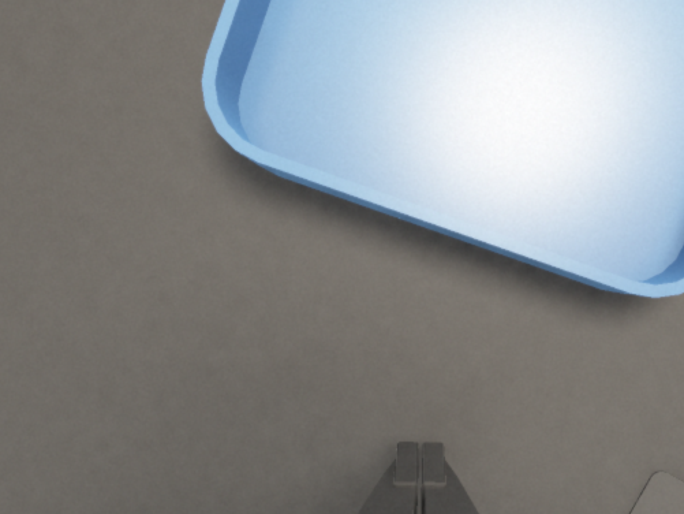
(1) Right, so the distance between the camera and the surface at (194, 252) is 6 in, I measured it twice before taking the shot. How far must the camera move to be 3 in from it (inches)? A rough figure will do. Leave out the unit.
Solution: 3
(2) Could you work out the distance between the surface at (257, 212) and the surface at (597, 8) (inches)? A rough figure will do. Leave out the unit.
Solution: 4
